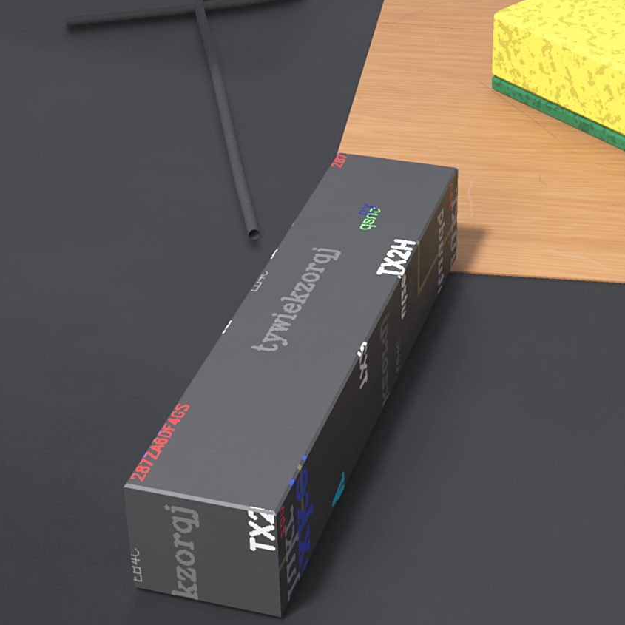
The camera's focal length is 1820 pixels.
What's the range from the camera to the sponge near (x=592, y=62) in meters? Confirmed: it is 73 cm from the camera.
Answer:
0.73
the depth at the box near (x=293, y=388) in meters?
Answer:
0.539
